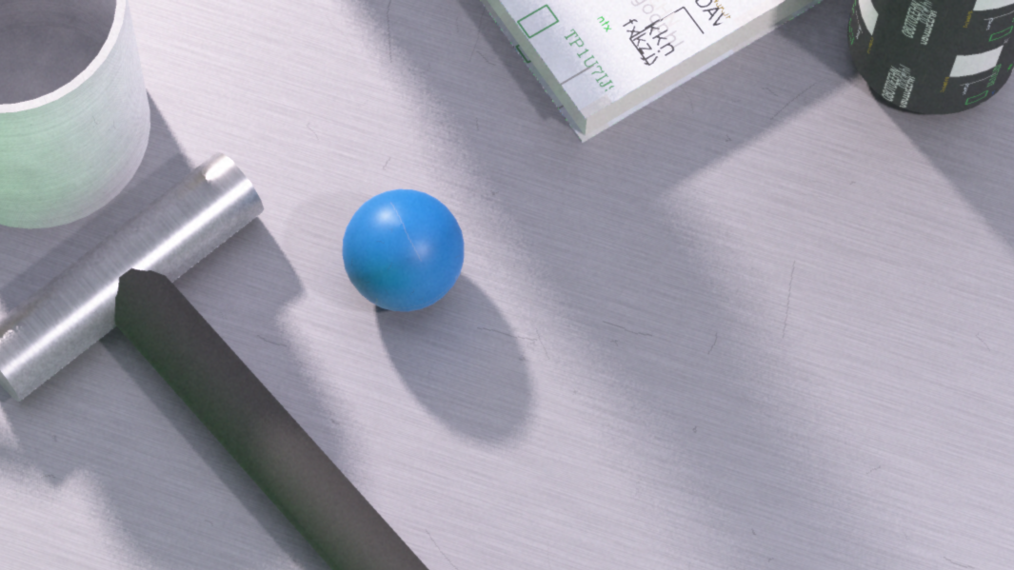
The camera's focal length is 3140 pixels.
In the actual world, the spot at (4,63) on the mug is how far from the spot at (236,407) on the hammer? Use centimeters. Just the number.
16.8
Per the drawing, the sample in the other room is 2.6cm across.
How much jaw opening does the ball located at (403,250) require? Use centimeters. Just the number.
4.1
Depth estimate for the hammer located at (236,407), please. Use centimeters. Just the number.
107.4
